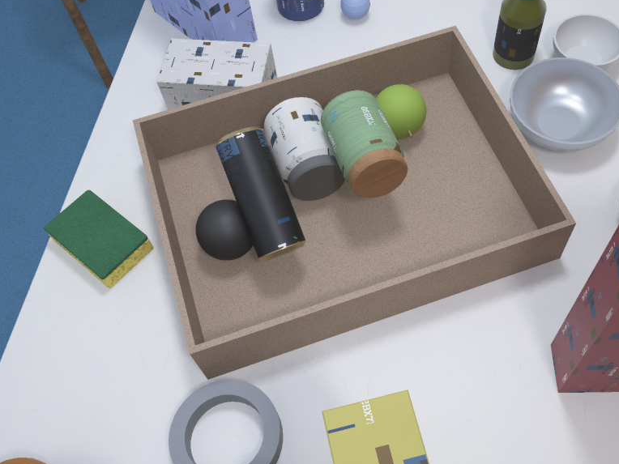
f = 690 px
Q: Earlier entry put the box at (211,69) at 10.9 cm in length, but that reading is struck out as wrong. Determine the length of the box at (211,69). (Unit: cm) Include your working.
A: Depth ≈ 84.5 cm
Edge pixels: (158, 77), (270, 44)
Size in the image = √((270 - 158)² + (77 - 44)²) = 117 px
Actual size = depth × size in the image / focal length = 84.5 × 117 / 690 = 14.3 cm
